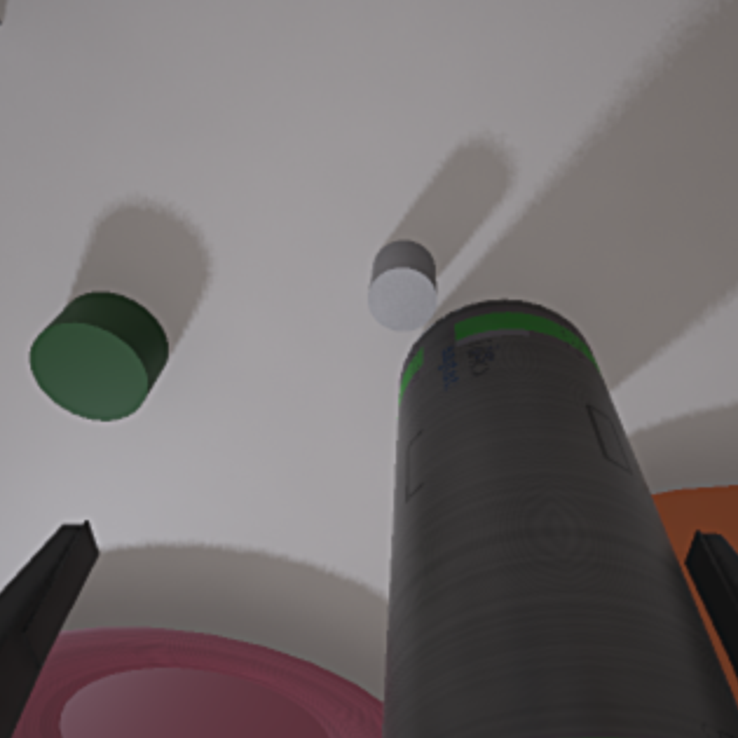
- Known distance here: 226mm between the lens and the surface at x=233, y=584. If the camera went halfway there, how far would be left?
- That would be 113mm.
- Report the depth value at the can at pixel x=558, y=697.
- Along the camera's viewing axis, the can at pixel x=558, y=697 is 73mm out.
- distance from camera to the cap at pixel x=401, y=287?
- The camera is separated from the cap at pixel x=401, y=287 by 147mm.
